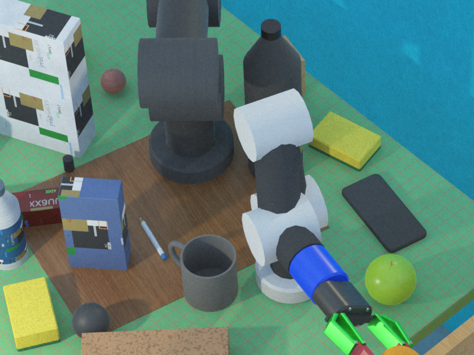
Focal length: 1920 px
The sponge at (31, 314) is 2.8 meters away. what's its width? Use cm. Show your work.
Depth = 280.0 cm (your figure)
Opposite edges: (10, 319), (53, 309)
Size in the image = √((53 − 10)² + (319 − 309)²) = 44 px
Physical size = depth × size in the image / focal length = 280.0 × 44 / 1920 = 6.4 cm
